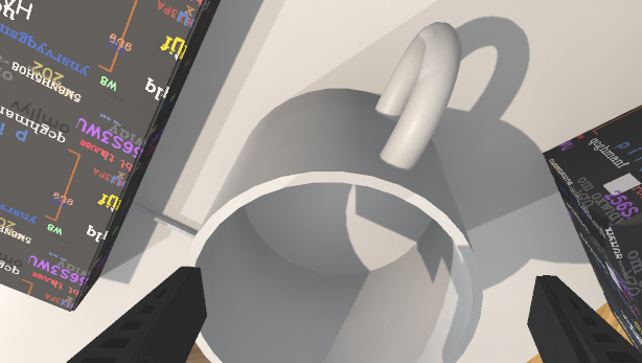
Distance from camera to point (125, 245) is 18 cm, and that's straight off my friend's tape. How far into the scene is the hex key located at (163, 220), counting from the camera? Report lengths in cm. 17.2 centimeters
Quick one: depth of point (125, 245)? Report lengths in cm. 18 centimeters
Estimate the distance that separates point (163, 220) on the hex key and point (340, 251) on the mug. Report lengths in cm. 5.8 centimeters
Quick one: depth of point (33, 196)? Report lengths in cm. 15.2 centimeters
